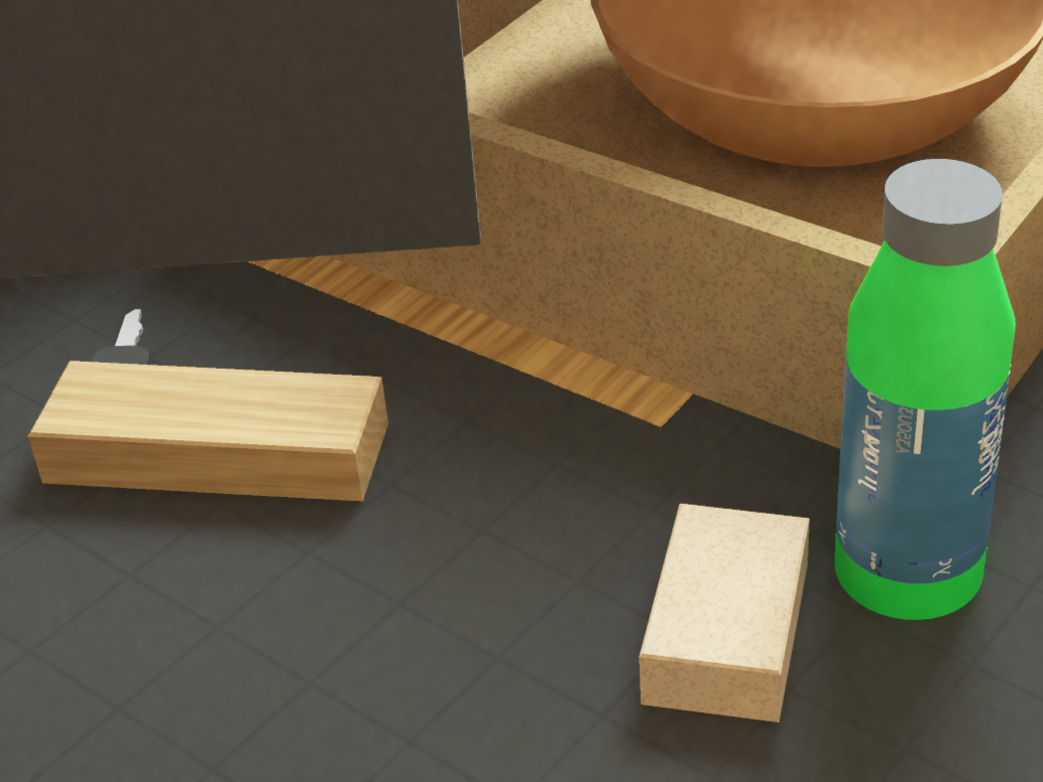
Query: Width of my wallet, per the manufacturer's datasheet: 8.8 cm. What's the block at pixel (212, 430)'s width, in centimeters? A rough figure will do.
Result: 4 cm.
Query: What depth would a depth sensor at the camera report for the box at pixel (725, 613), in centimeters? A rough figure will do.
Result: 52 cm.
